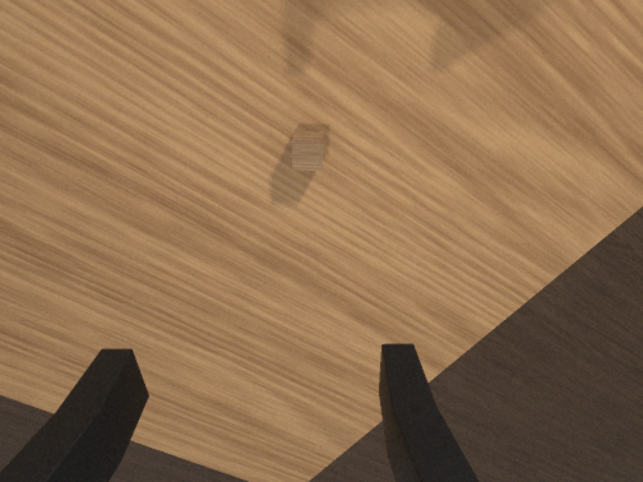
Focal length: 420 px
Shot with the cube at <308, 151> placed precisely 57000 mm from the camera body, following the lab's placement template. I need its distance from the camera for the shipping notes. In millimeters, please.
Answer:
It looks closer to 305 mm, so I'd double-check that 57000 mm.
